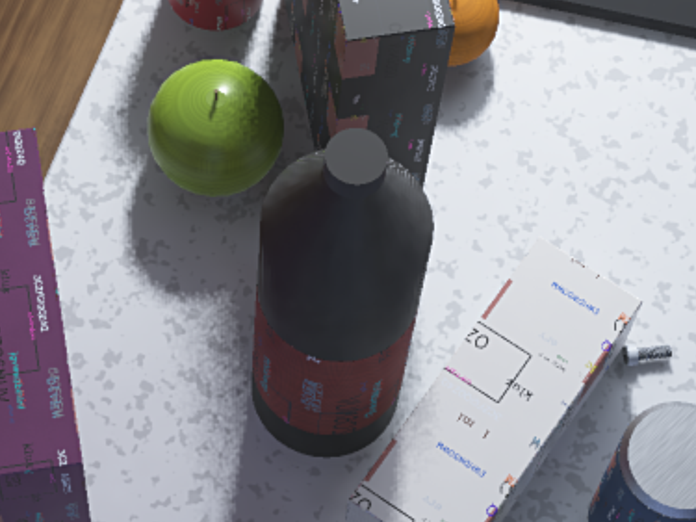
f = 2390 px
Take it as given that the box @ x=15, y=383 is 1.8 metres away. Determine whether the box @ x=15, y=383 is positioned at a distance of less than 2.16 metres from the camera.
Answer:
yes
